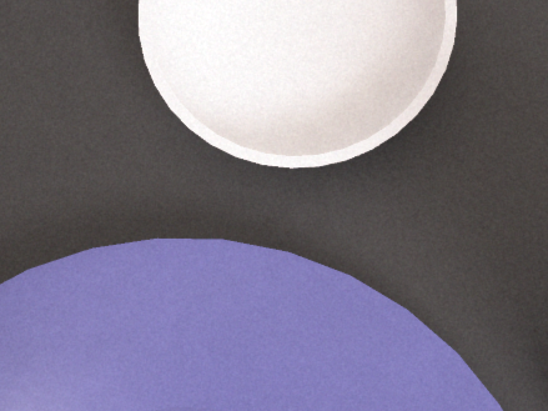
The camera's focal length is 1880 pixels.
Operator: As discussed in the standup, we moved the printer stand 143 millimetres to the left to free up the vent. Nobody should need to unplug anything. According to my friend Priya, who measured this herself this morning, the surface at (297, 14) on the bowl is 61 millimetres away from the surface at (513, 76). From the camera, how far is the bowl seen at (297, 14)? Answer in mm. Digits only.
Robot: 516
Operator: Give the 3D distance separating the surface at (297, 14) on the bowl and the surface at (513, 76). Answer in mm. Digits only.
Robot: 61
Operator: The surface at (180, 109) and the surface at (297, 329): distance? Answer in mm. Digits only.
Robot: 64
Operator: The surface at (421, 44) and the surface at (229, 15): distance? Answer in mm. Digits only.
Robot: 54
